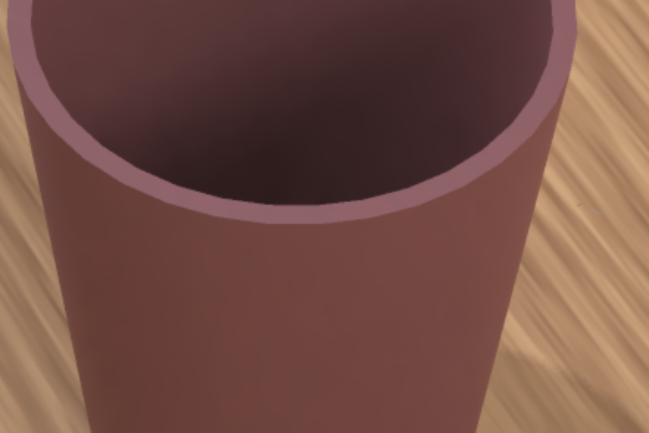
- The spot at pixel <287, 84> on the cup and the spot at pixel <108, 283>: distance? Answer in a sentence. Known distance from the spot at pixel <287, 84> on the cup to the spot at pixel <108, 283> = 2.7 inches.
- Going straight from the spot at pixel <287, 84> on the cup to the spot at pixel <108, 283> covers 2.7 inches.
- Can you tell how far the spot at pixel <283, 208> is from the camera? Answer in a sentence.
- The spot at pixel <283, 208> is at a depth of 22.5 inches.
